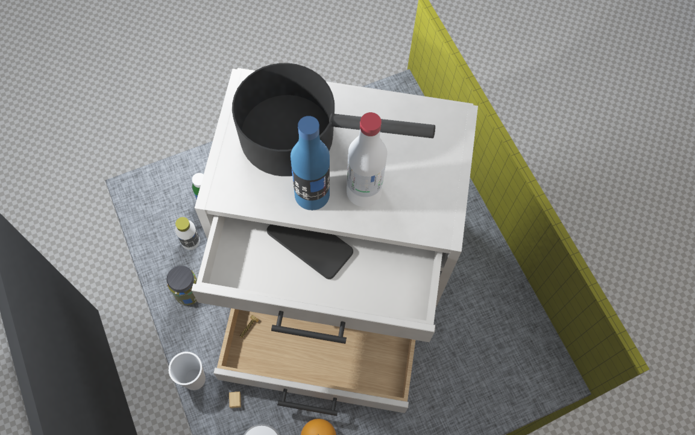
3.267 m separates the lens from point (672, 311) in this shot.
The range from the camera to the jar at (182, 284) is 2.036 m.
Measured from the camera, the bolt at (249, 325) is 2.091 m away.
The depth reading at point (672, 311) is 3.267 m.
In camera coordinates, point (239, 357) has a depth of 2.071 m.
